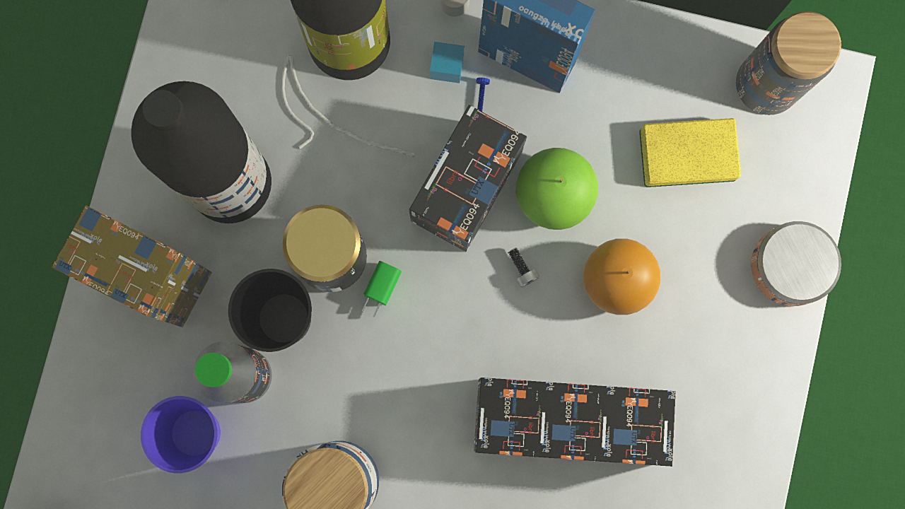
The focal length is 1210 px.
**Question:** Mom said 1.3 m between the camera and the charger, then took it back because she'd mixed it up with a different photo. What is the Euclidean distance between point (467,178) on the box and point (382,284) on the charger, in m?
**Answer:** approx. 0.142 m

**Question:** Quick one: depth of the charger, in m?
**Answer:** approx. 1.232 m

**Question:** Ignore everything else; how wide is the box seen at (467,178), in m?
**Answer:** approx. 0.068 m

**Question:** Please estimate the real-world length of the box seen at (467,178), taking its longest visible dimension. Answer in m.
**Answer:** approx. 0.129 m

